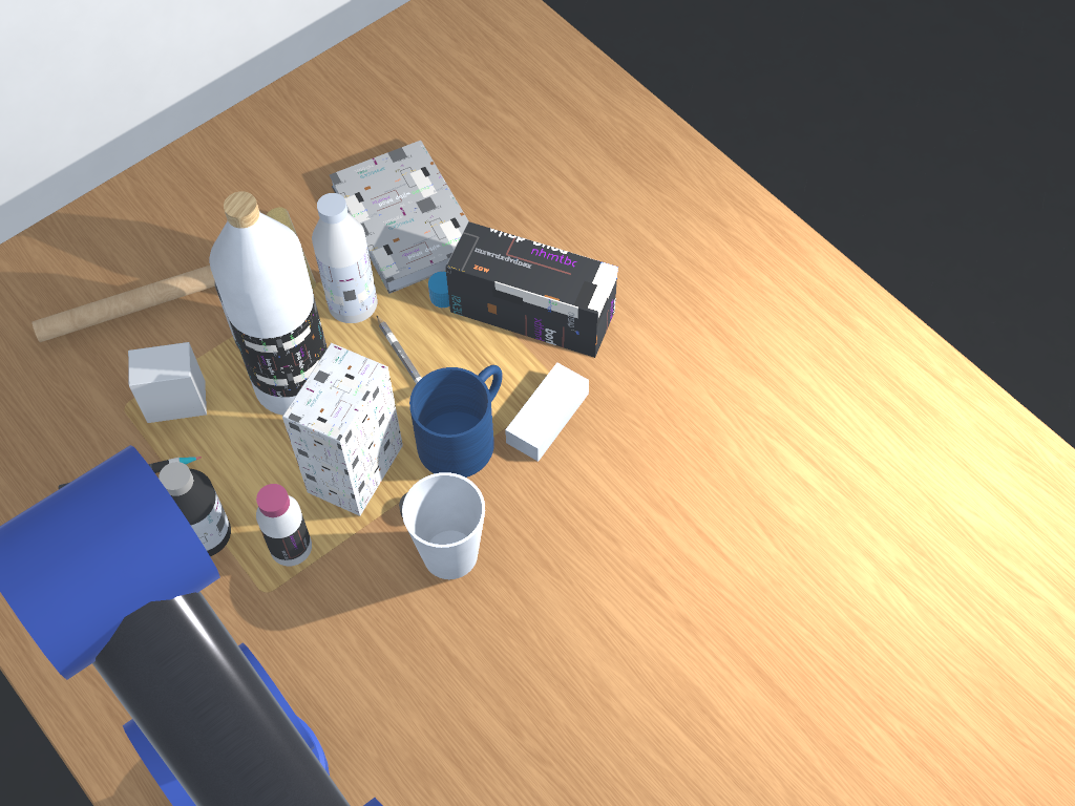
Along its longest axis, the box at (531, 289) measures 0.19 m.
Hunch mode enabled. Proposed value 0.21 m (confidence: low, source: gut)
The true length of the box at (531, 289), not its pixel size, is 0.19 m.
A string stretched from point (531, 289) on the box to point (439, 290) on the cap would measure 0.13 m.
